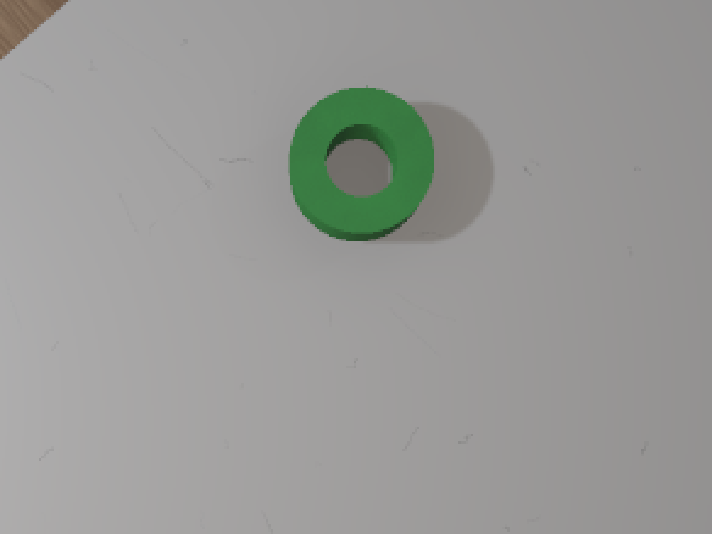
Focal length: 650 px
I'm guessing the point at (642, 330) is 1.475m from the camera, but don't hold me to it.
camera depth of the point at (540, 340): 0.315m
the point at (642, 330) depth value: 0.32m
